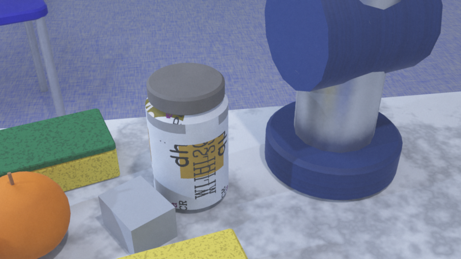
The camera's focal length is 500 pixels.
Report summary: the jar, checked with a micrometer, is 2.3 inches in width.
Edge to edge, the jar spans 2.3 inches.
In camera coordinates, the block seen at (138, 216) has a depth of 13.6 inches.
